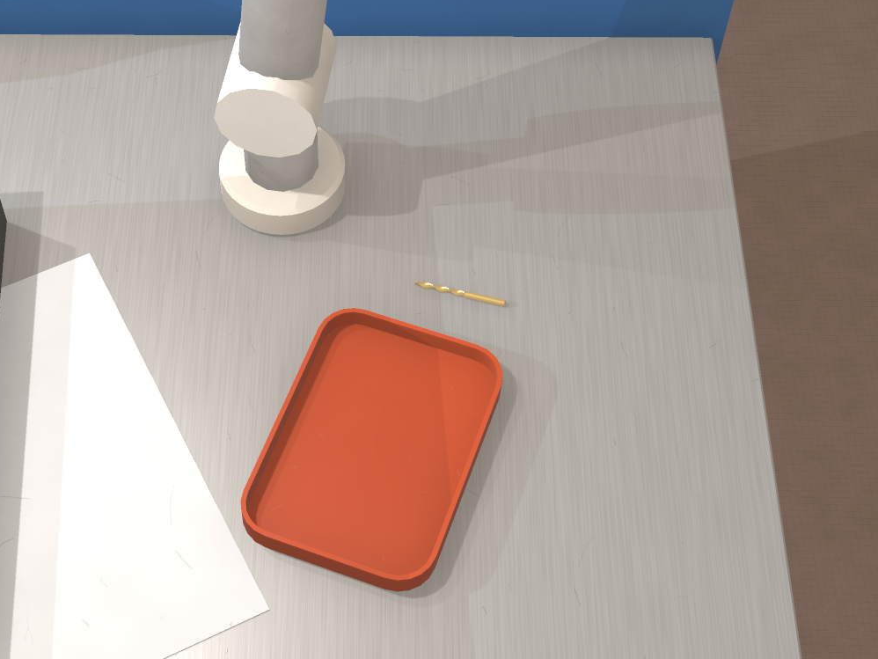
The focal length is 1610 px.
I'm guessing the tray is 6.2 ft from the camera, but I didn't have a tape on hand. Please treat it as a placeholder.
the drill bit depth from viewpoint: 4.4 ft
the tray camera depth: 4.1 ft
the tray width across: 0.5 ft
